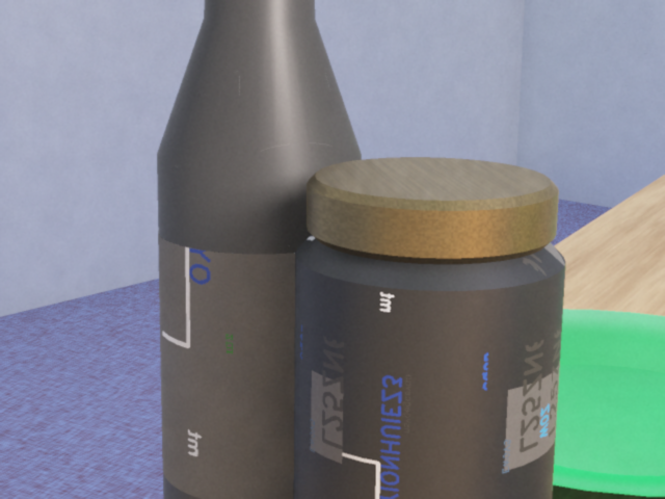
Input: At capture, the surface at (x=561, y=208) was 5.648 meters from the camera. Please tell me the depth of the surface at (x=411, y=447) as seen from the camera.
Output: roughly 0.387 meters
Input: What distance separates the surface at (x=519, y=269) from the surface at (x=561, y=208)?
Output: roughly 5.352 meters
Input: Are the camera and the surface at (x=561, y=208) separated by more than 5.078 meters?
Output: yes
